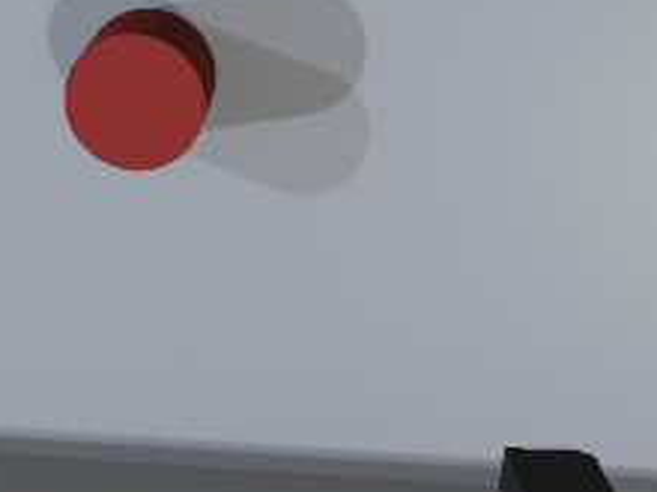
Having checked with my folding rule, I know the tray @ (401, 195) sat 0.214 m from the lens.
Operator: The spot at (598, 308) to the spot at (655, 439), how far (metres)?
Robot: 0.025 m.
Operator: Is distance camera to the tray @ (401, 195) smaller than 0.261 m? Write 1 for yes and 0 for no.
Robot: 1
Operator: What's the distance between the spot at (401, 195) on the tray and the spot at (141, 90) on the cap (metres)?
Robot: 0.045 m.
